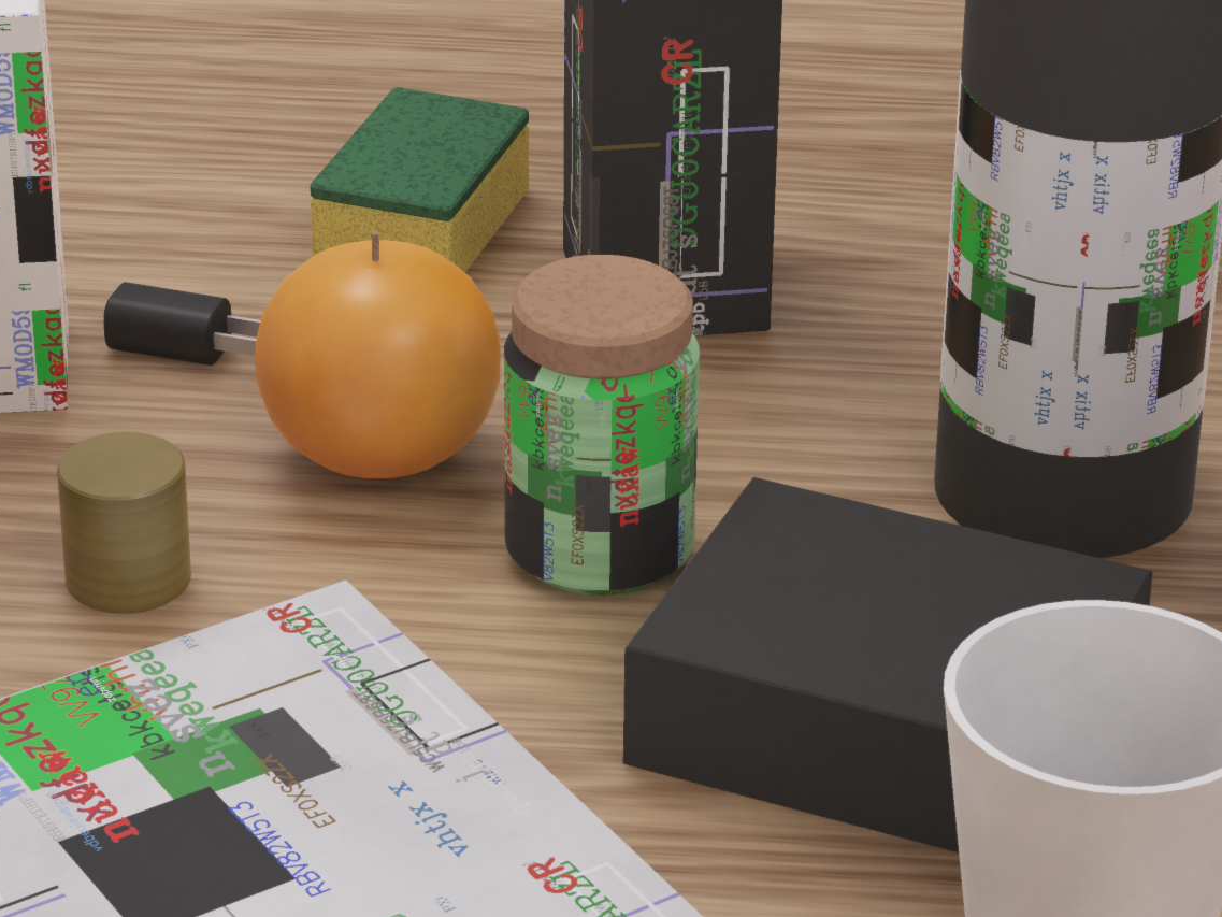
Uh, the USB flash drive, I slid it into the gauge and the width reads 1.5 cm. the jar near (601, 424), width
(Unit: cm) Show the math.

Depth ≈ 125.1 cm
Edges: (504, 425), (696, 425)
Apparent size = 696 - 504 = 192 px
Focal length ≈ 3900 px
Actual size = depth × apparent size / focal length = 125.1 × 192 / 3900 = 6.2 cm
